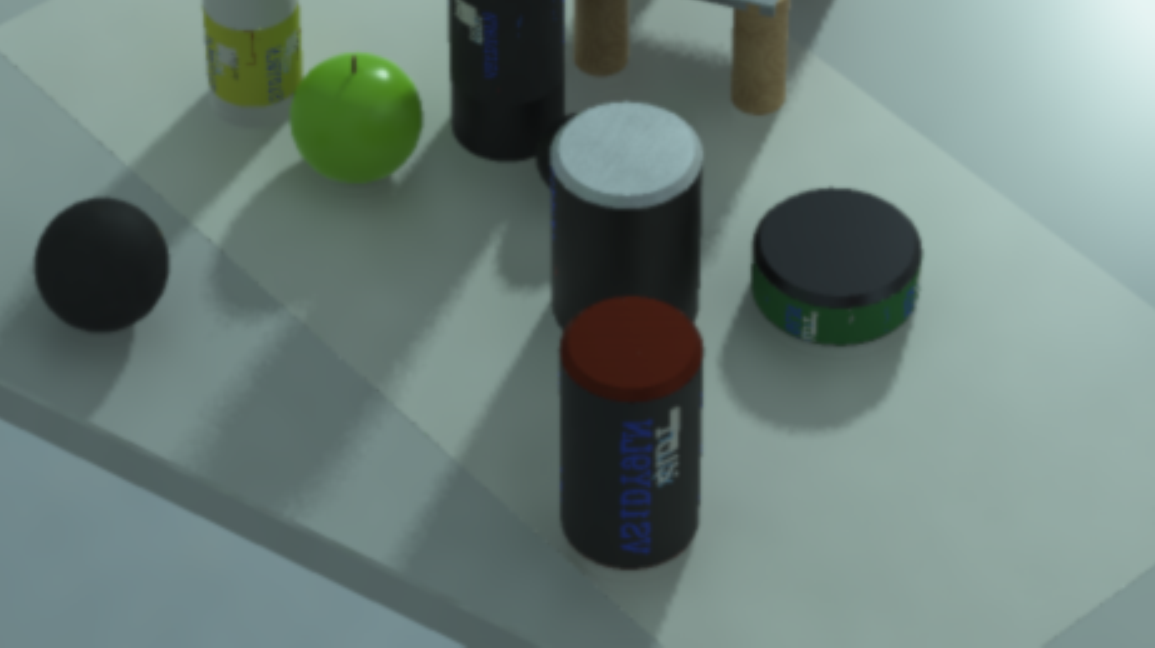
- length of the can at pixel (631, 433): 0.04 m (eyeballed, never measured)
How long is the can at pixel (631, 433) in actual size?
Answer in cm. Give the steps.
Depth ≈ 191.9 cm
Edges: (631, 297), (631, 568)
Apparent span = 568 − 297 = 271 px
Focal length ≈ 4150 px
Real span = depth × apparent span ÷ focal length = 191.9 × 271 ÷ 4150 = 12.5 cm
